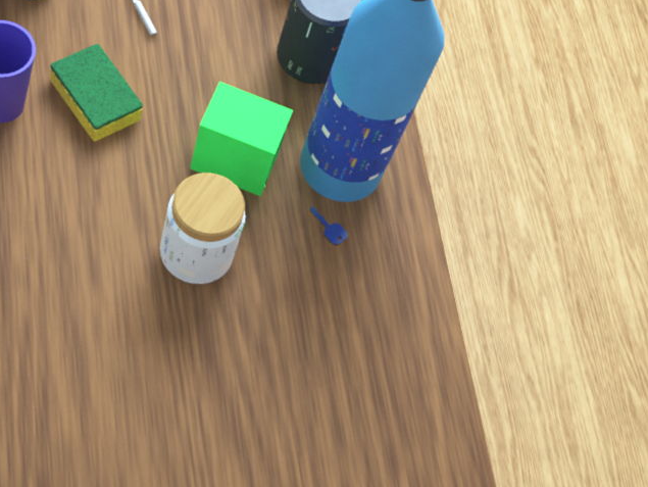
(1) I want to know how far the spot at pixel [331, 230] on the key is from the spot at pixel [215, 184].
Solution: 6.5 inches
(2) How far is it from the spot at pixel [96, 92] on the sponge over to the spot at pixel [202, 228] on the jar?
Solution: 8.8 inches
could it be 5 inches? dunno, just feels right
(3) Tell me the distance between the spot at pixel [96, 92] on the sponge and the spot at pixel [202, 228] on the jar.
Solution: 8.8 inches
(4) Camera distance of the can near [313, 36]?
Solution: 52.7 inches
